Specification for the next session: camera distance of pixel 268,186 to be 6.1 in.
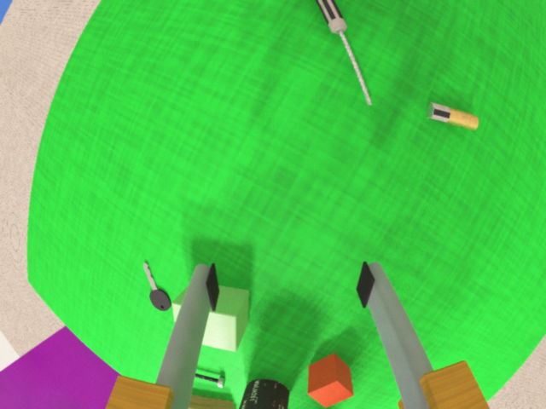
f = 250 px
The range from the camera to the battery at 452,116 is 6.4 in.
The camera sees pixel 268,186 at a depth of 8.1 in.
